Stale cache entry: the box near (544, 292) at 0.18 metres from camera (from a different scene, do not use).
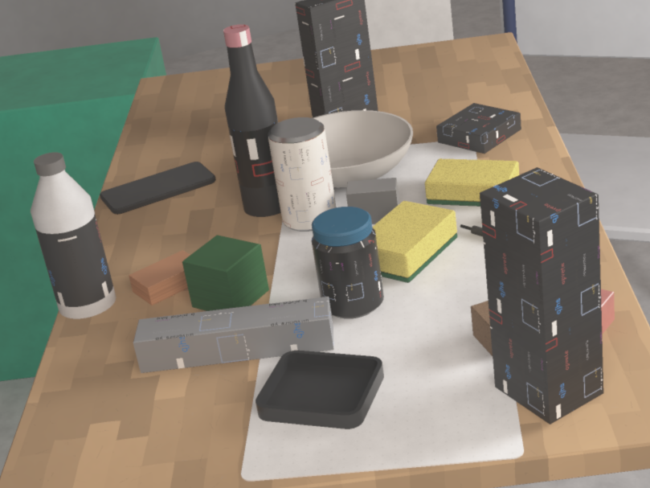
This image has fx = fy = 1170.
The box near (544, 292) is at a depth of 0.949 metres.
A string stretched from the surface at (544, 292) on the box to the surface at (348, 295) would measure 0.284 metres.
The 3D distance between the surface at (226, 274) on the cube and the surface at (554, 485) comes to 1.298 metres.
